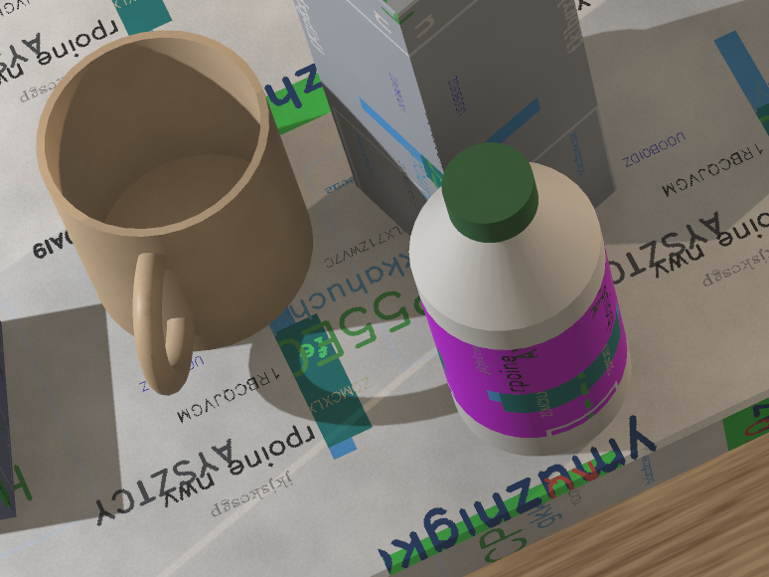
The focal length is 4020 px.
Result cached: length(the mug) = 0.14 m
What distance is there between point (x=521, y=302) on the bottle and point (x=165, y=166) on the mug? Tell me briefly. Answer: 0.25 m
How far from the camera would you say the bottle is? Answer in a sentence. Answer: The depth is 1.56 m.
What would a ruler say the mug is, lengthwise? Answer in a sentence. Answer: It's 0.14 m long.
